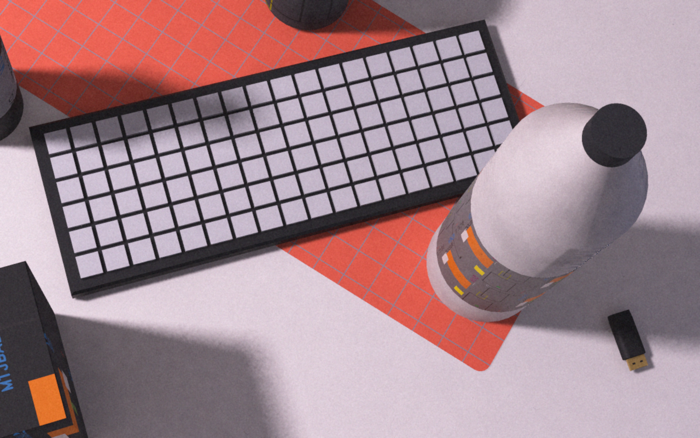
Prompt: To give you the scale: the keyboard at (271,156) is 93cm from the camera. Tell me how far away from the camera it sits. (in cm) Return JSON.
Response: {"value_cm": 93}

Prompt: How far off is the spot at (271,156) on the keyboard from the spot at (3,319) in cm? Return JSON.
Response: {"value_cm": 26.8}

